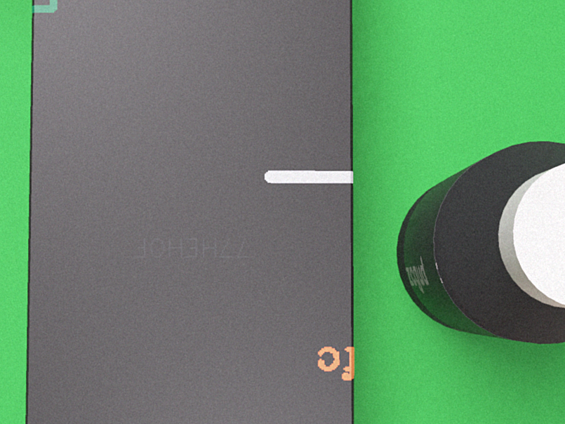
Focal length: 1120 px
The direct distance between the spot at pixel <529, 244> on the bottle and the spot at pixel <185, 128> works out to 4.2 inches.
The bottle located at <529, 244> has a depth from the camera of 9 inches.
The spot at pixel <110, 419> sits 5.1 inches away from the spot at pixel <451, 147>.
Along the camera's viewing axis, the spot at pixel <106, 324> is 11.6 inches out.
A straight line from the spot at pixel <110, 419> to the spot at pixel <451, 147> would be 5.1 inches long.
